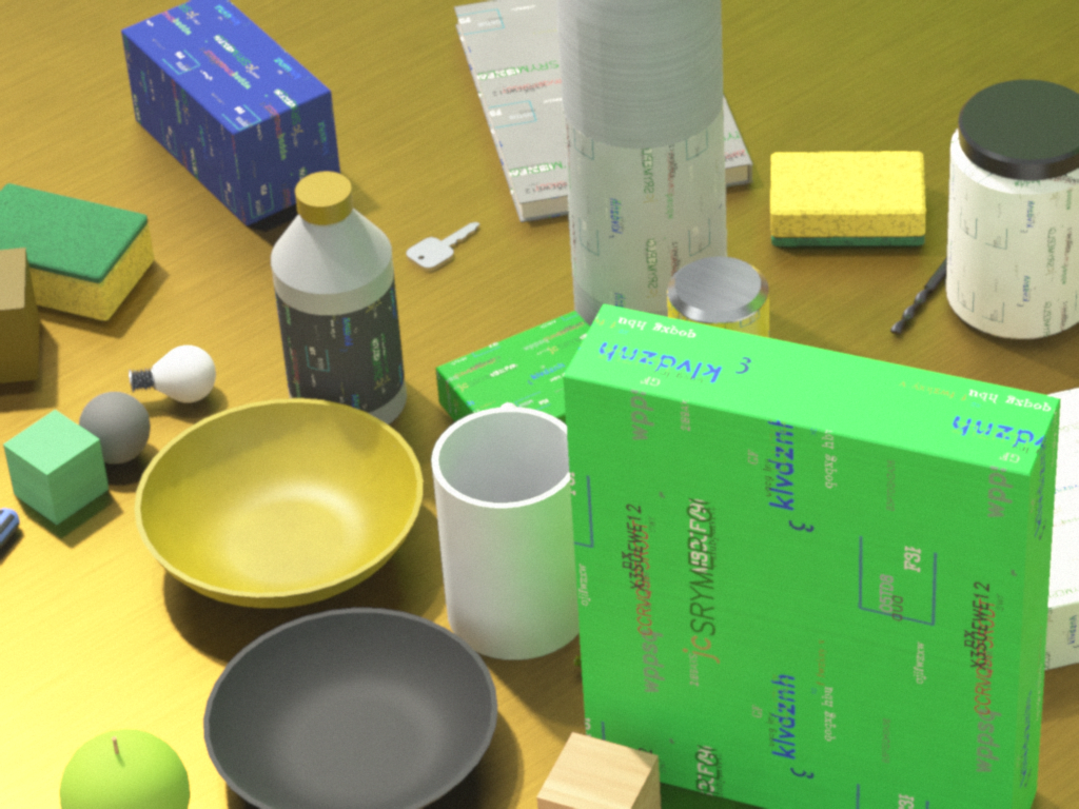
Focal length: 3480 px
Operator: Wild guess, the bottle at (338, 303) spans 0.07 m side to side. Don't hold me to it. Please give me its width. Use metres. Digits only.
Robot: 0.06
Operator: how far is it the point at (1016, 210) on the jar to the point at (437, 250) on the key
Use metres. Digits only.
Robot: 0.36
